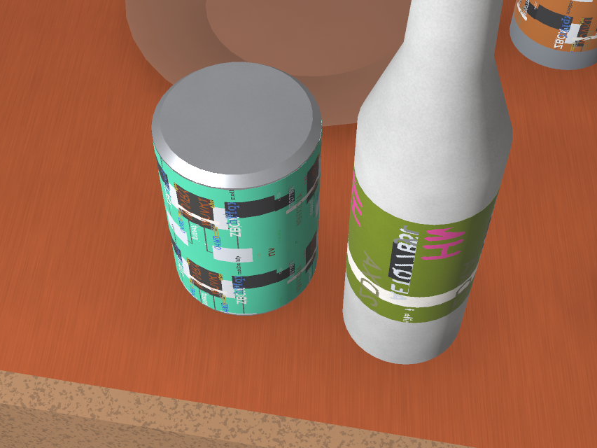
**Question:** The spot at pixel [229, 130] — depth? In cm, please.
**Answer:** 39.7 centimetres

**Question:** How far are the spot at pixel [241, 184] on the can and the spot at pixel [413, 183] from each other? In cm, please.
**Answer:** 7.7 centimetres

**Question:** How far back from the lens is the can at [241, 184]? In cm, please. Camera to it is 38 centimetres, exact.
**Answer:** 38 centimetres

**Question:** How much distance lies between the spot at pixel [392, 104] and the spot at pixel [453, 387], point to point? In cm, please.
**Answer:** 16.8 centimetres

